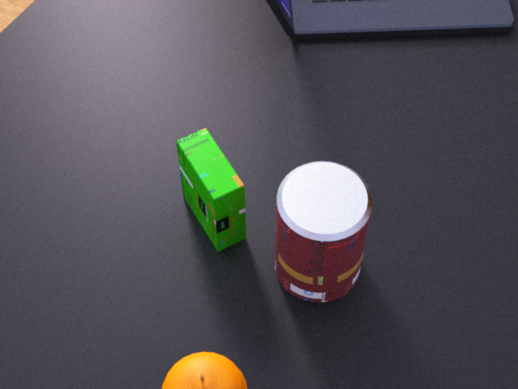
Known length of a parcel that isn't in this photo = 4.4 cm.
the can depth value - 66.7 cm.
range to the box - 71.9 cm.
